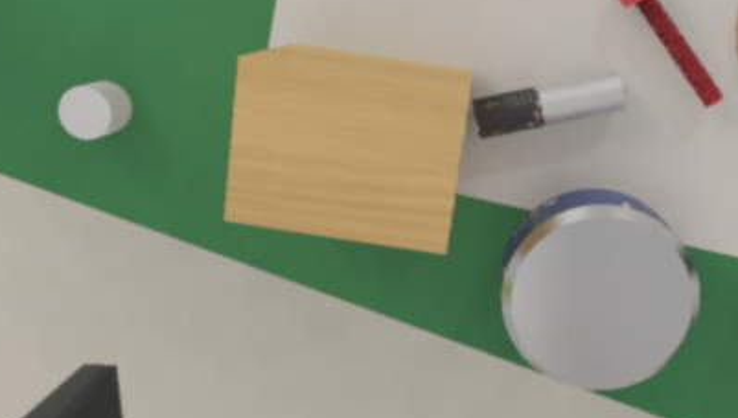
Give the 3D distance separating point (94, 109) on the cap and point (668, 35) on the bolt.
Approx. 252 millimeters
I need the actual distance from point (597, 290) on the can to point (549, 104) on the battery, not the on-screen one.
Approx. 82 millimeters
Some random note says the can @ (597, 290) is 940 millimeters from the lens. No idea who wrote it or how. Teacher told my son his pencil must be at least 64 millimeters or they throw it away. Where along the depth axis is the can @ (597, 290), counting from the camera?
Approx. 309 millimeters
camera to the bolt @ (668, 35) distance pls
Approx. 295 millimeters
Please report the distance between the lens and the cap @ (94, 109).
Approx. 339 millimeters
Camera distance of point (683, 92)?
Approx. 312 millimeters
